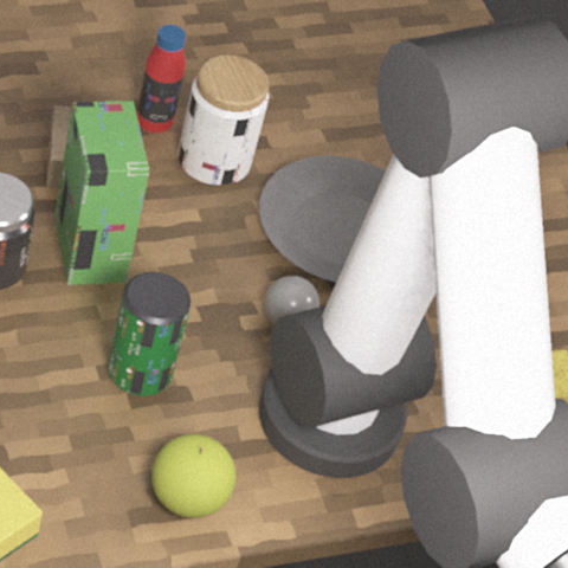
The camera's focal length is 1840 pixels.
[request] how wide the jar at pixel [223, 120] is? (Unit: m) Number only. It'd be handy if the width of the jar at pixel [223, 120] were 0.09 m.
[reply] 0.08
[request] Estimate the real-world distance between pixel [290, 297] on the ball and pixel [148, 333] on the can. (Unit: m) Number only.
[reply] 0.19
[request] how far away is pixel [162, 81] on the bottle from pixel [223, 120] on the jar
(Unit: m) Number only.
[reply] 0.1
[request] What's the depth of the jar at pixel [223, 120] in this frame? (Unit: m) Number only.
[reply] 1.96
